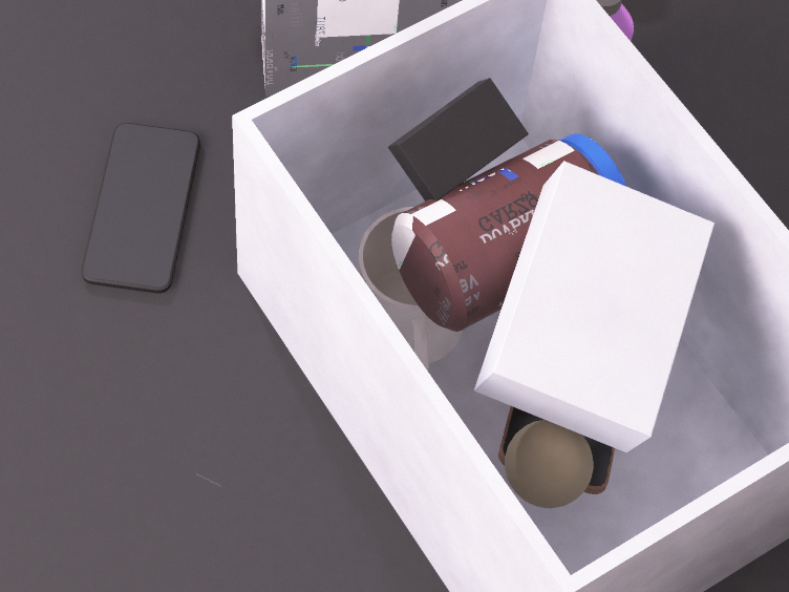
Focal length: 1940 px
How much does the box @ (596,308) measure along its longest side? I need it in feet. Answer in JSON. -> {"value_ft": 0.5}
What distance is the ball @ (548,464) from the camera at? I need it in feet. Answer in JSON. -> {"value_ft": 4}
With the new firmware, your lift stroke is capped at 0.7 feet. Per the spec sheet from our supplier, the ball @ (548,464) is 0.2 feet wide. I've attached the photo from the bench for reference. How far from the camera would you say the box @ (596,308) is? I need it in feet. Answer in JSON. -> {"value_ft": 4.4}
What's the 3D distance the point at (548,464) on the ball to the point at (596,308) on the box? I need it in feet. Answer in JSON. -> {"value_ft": 0.4}
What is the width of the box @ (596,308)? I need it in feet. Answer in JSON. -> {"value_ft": 0.4}
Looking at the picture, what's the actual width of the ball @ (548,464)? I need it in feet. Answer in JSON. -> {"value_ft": 0.2}
